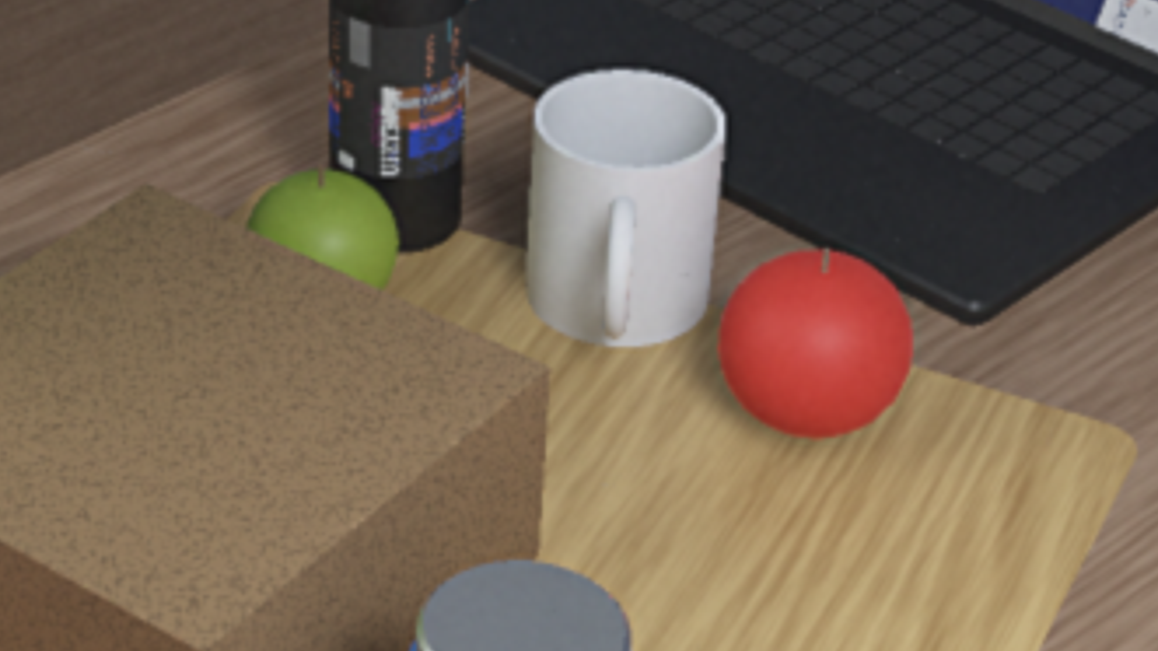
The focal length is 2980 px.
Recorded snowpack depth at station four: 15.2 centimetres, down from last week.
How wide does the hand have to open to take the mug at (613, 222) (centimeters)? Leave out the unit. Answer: 7.7
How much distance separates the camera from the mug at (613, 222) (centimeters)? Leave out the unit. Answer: 119.8
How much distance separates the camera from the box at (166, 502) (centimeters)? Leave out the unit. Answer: 102.8
